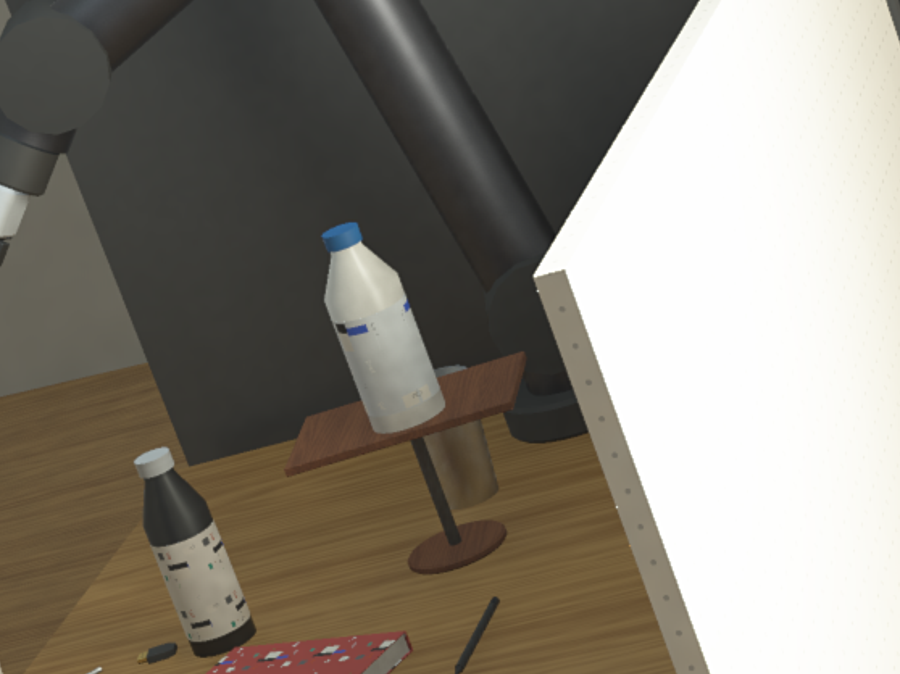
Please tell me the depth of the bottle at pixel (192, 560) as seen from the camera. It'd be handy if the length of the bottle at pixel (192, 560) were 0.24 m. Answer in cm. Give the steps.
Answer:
Actual size ≈ 17.8 cm
Opposite edges: (149, 451), (229, 650)
Size in pixels = √((229 - 149)² + (650 - 451)²) = 214 px
Focal length ≈ 3560 px
Distance from the camera = focal length × actual size / size in pixels = 3560 × 17.8 / 214 = 296.1 cm
